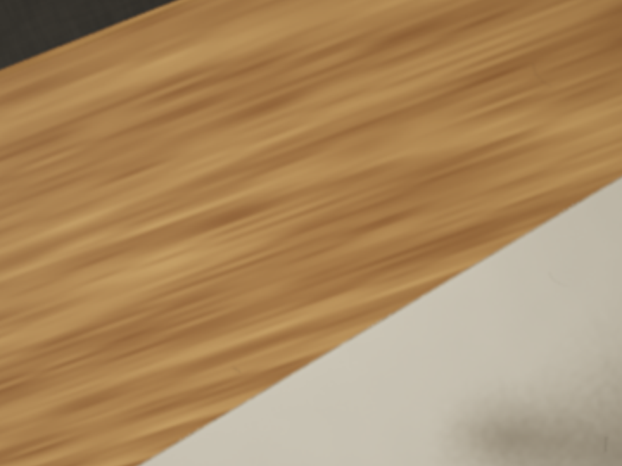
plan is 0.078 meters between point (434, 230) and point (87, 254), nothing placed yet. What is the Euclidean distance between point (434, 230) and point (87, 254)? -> 0.088 meters
